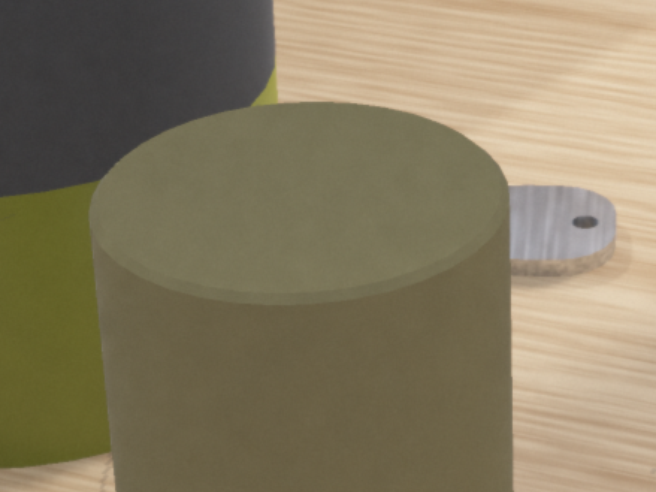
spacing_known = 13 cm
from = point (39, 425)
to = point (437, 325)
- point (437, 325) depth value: 23 cm
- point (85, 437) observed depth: 35 cm
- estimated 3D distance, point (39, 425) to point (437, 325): 13 cm
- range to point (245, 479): 23 cm
